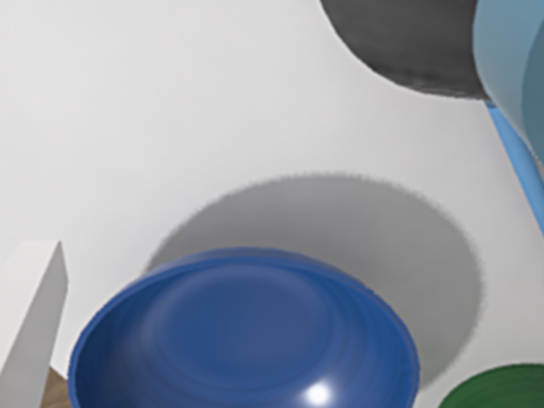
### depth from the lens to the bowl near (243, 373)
I'd estimate 12.4 inches.

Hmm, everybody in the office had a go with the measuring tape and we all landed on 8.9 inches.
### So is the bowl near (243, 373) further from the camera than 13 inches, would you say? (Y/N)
N

